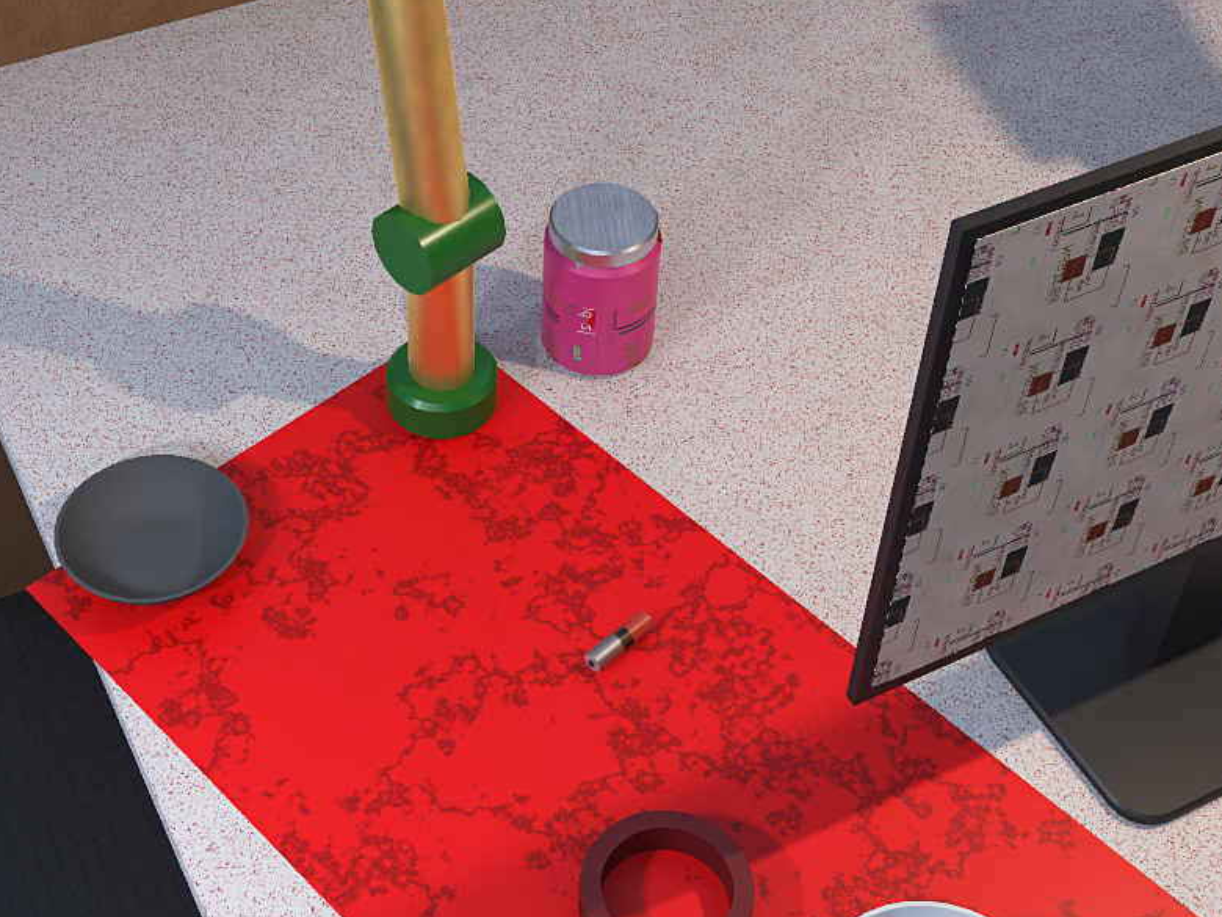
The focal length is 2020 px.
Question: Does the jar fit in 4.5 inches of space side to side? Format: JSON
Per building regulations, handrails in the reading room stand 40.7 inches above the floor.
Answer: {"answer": true}

